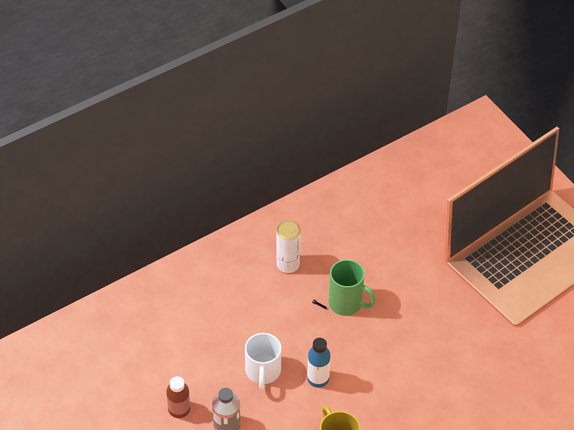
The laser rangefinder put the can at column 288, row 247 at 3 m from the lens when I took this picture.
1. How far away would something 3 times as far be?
It works out to 9 m.
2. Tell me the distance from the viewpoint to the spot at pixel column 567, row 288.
The camera depth at the spot at pixel column 567, row 288 is 3.05 m.
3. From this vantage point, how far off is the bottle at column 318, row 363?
Measured from the camera, the bottle at column 318, row 363 is 2.84 m away.
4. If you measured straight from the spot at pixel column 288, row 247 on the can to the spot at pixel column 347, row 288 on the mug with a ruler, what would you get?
The 3D distance between the spot at pixel column 288, row 247 on the can and the spot at pixel column 347, row 288 on the mug comes to 0.15 m.
